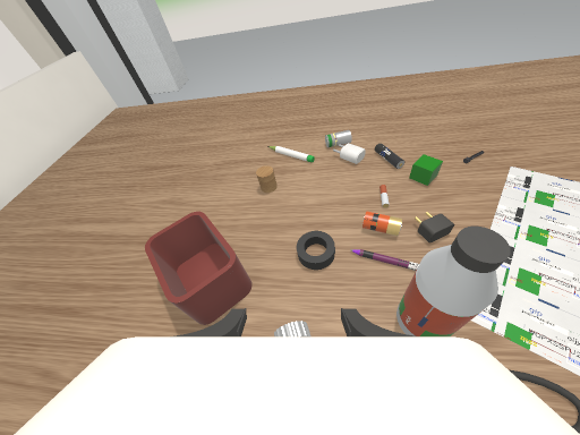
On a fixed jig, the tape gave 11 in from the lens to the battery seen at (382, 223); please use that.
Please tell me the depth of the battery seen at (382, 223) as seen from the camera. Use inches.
11 in
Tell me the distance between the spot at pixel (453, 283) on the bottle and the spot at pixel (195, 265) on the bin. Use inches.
Approx. 10.3 in
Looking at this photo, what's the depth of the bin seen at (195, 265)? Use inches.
Approx. 11.7 in
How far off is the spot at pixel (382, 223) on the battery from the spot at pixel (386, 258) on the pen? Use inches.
Approx. 1.6 in
